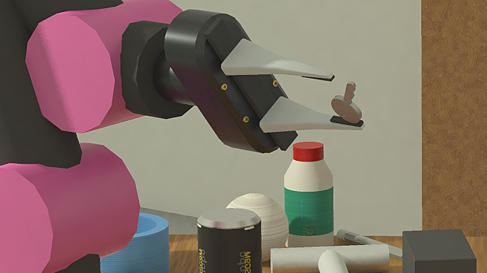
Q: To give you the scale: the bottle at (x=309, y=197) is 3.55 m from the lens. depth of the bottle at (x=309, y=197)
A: 3.55 m.
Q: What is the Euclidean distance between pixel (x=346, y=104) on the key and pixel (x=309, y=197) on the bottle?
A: 0.96 m.
